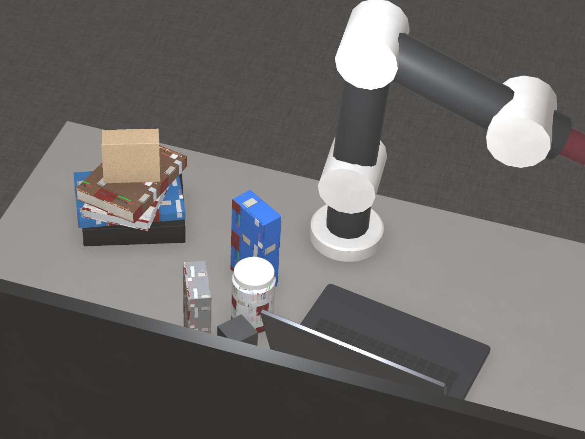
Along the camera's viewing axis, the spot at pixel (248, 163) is 3.95 m out.
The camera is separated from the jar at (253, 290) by 2.36 m.
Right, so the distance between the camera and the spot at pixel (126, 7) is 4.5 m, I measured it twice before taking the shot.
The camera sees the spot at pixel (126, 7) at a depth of 4.5 m.
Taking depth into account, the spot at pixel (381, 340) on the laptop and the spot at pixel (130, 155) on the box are 0.56 m apart.
